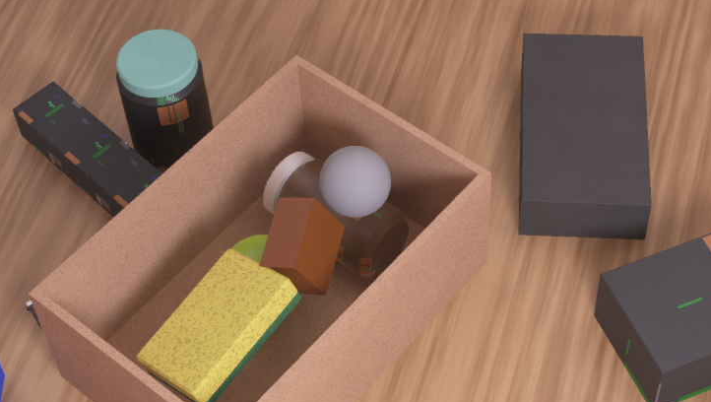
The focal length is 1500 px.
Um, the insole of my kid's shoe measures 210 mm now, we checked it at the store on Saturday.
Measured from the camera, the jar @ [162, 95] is 1242 mm away.
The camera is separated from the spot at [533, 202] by 1222 mm.
